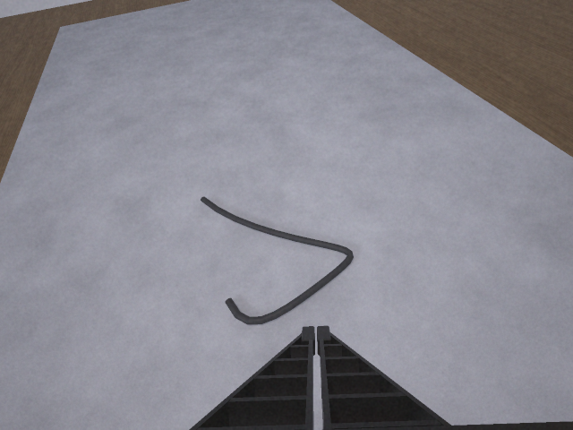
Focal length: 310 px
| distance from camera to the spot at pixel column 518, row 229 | 0.29m. |
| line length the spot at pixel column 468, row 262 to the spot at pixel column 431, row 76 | 0.36m. |
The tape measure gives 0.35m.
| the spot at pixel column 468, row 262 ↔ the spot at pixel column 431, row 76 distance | 0.35m. |
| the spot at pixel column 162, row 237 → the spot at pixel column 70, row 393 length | 0.15m. |
